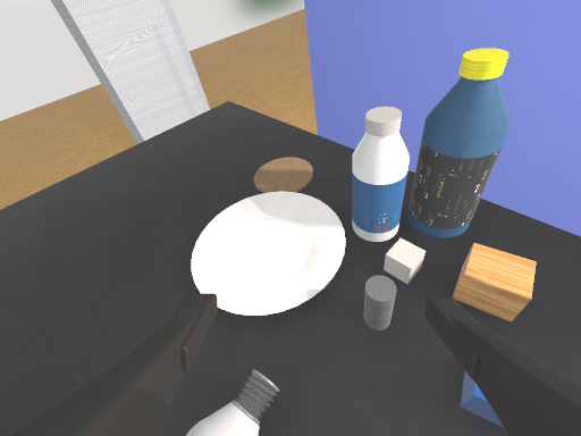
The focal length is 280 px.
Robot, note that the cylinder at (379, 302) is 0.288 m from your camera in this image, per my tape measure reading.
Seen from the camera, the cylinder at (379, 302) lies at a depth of 0.288 m.
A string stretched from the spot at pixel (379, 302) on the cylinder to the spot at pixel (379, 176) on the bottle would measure 0.147 m.
